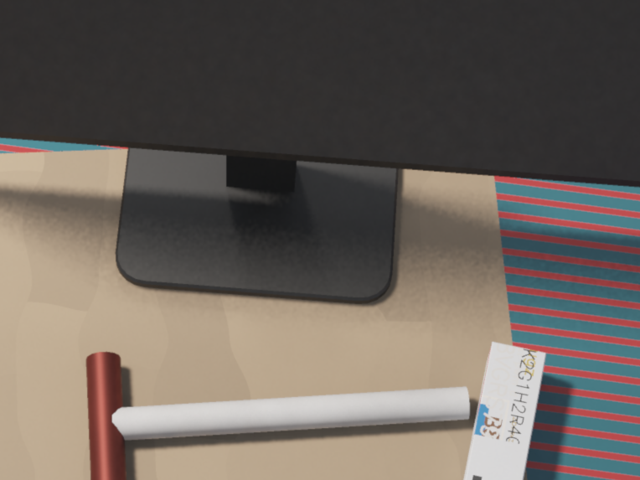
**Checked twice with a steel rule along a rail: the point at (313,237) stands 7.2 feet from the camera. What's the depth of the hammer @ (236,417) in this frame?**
Around 6.8 feet

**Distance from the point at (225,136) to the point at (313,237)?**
Around 0.5 feet

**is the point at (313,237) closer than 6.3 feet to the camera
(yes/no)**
No

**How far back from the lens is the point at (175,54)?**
Around 6.4 feet

